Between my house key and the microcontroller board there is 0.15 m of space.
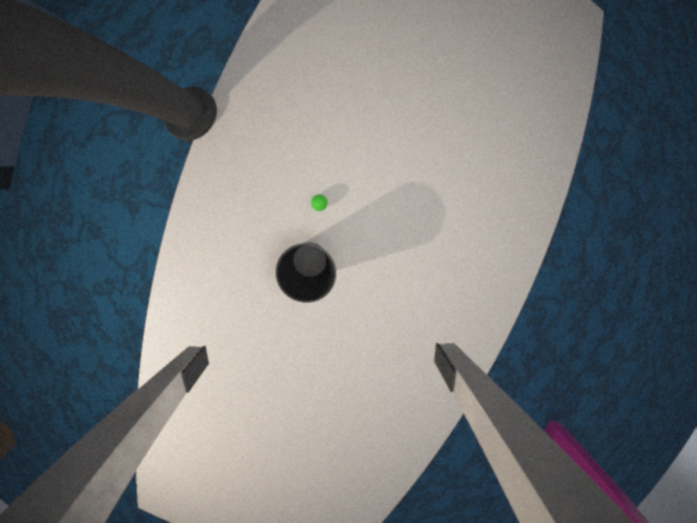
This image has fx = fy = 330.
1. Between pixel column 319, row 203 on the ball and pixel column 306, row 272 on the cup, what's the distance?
0.114 m.
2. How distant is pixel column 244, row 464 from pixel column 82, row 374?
1.263 m.
